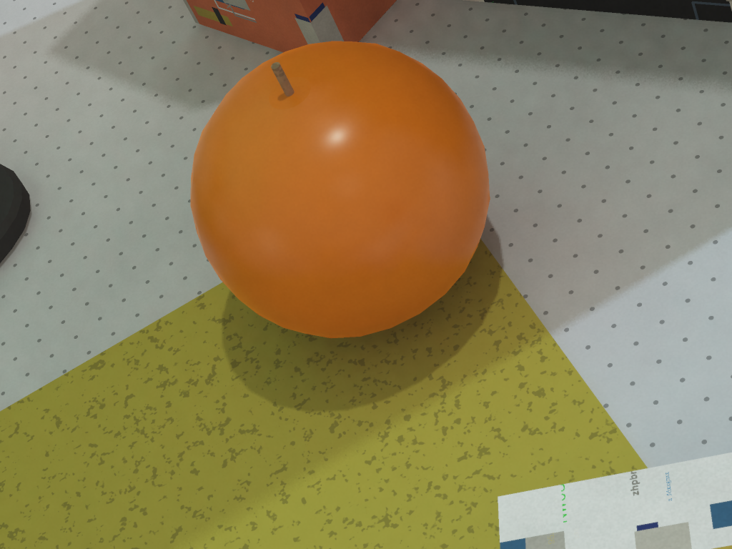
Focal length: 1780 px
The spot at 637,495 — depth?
It's roughly 41.4 cm from the lens.
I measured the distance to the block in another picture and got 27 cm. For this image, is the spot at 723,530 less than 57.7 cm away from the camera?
yes
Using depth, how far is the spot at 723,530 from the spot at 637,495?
That's roughly 2.3 cm.
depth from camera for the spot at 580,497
Looks like 41.9 cm.
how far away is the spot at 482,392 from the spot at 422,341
That's roughly 2.8 cm.
